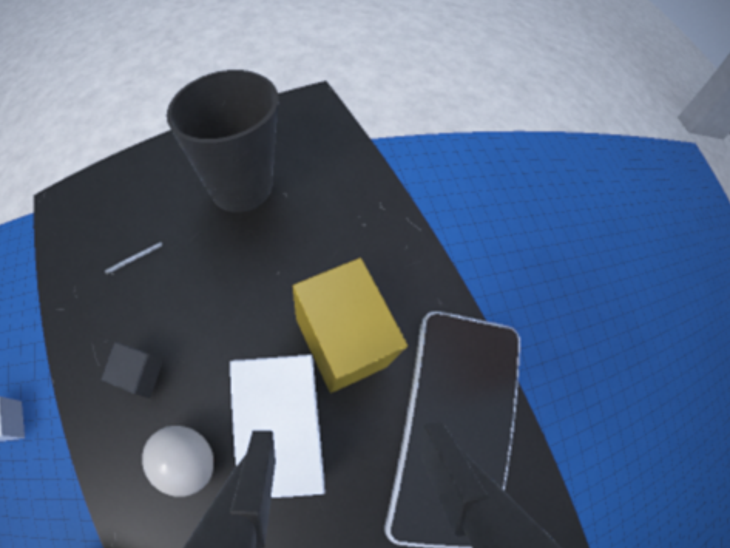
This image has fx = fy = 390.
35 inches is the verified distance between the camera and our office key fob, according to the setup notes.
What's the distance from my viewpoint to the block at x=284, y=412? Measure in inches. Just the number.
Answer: 6.9
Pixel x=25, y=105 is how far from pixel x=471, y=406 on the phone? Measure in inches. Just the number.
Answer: 75.9
